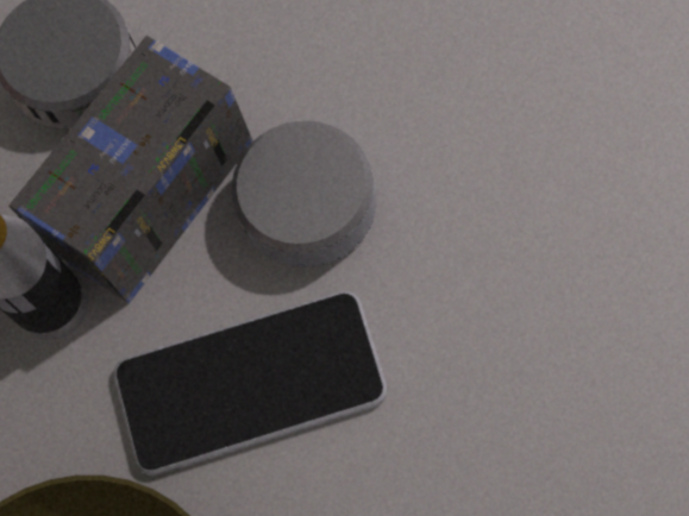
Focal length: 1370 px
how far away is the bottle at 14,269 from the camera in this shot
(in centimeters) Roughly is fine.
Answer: 75
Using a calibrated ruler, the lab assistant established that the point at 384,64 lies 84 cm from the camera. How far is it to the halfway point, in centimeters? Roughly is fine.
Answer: 42
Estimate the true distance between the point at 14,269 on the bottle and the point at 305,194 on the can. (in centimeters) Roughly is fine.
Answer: 16
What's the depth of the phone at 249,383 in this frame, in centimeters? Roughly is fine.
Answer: 77
